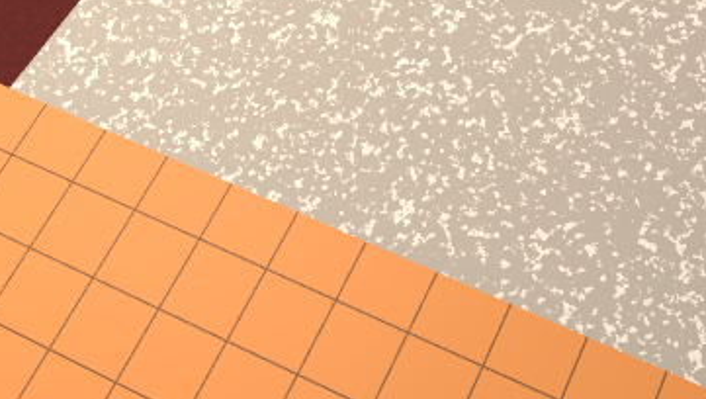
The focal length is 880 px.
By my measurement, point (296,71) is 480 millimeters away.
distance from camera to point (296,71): 480 millimeters
